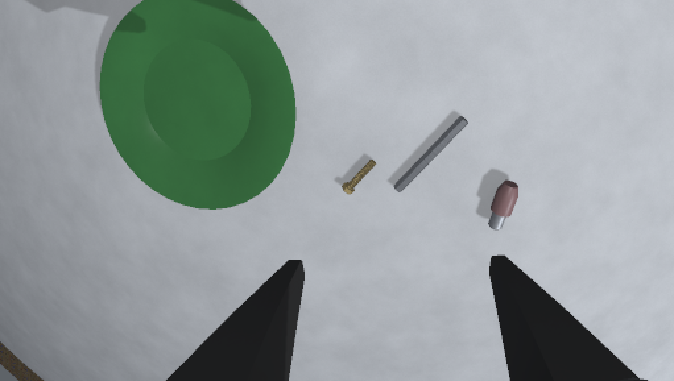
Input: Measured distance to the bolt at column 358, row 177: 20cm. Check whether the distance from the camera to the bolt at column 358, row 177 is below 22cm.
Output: yes
